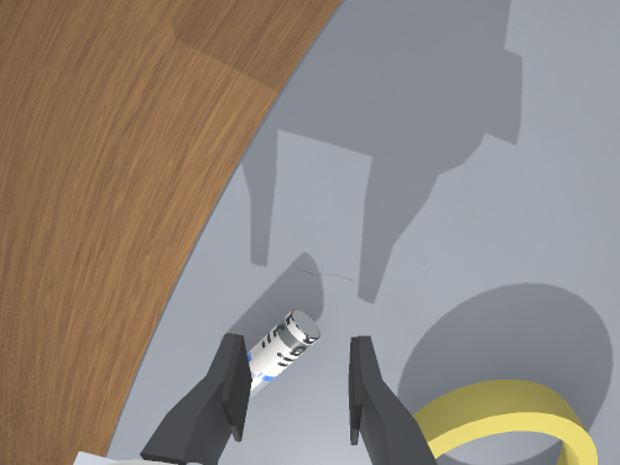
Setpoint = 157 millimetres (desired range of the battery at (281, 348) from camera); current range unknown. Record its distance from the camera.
130 millimetres.
